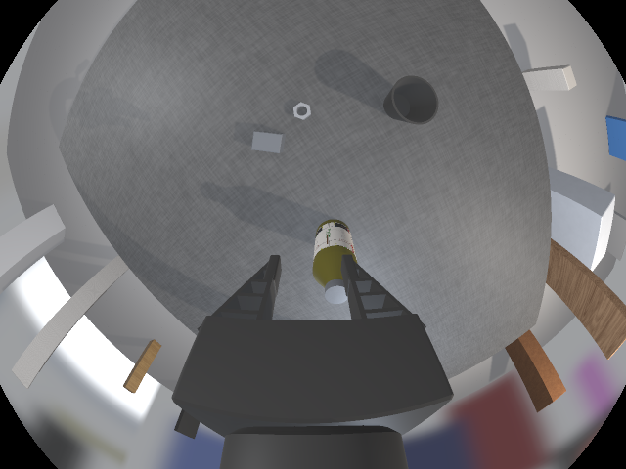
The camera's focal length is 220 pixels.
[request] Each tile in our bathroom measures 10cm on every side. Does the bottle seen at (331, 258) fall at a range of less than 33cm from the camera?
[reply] yes
